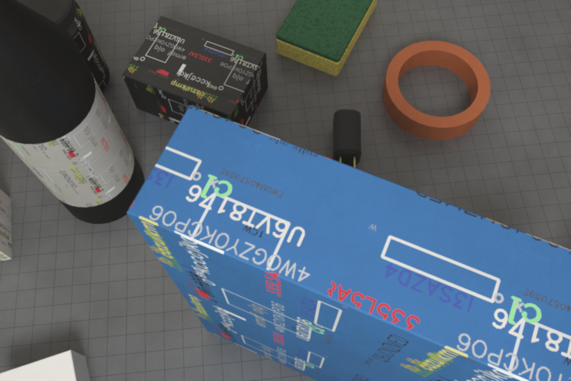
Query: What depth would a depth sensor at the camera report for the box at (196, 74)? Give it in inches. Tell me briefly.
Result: Close to 20.7 inches.
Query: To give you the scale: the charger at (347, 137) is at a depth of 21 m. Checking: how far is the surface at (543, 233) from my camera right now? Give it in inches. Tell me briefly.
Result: About 20.5 inches.
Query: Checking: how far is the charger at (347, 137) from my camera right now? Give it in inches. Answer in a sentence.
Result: Roughly 20.7 inches. The 21 m figure must have the wrong number or unit.
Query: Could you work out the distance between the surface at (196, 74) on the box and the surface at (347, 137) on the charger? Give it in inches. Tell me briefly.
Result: ~5.8 inches
